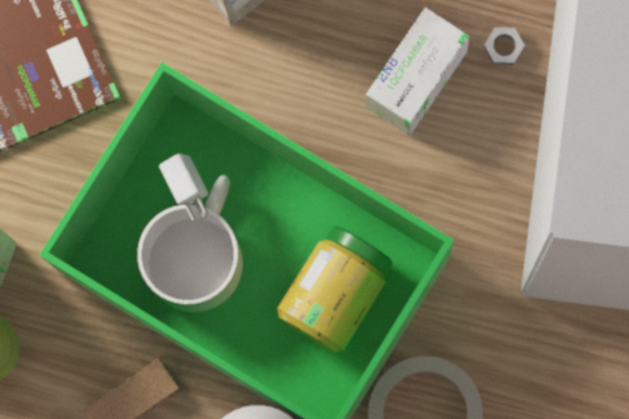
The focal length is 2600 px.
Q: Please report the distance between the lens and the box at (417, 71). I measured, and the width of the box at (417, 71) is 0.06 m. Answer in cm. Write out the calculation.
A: Actual size = 6.0 cm, as given
Edges: (393, 55), (442, 88)
Size in the image = sqrt((442 - 393)**2 + (88 - 55)**2) = 59 px
Depth = focal length * actual size / size in the image = 2600 * 6.0 / 59 = 264.4 cm
